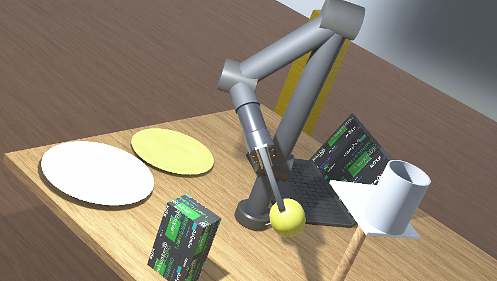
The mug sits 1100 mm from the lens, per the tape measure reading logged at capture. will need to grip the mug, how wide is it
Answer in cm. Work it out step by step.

Distance ≈ 110.0 cm, as given
Endpoints: (375, 187), (417, 208)
Apparent span = √((417 - 375)² + (208 - 187)²) = 47 px
Focal length ≈ 650 px
Physical span = distance · apparent span / focal length = 110.0 · 47 / 650 = 8.0 cm
